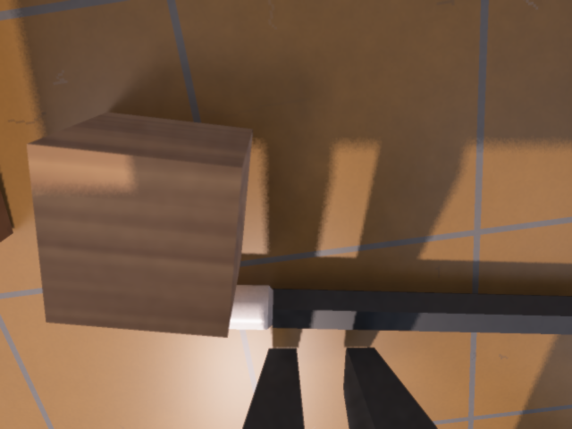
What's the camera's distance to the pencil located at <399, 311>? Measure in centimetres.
Its depth is about 9.2 cm.
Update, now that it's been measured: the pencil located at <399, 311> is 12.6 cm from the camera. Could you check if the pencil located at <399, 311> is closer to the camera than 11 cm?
No
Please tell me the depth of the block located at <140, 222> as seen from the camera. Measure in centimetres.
8.4 cm from the camera.
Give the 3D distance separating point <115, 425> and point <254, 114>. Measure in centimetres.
Straight line: 12.6 cm.
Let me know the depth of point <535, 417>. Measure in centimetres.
The camera is 16 cm from point <535, 417>.
